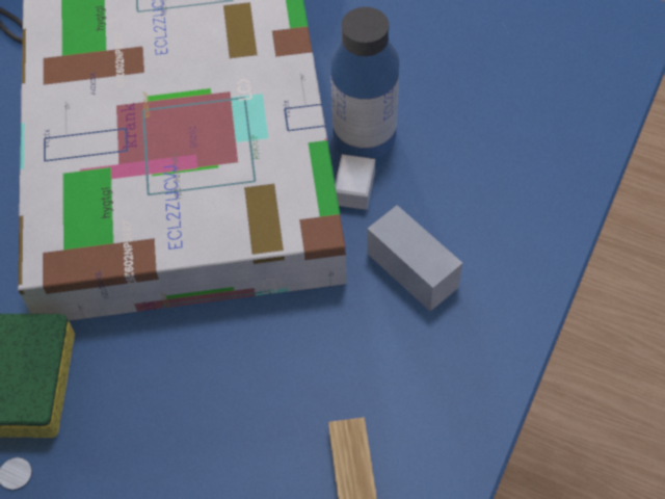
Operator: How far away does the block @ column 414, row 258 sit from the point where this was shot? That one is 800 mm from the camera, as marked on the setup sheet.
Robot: 800 mm.
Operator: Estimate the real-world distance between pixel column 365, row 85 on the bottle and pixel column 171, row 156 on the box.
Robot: 160 mm.
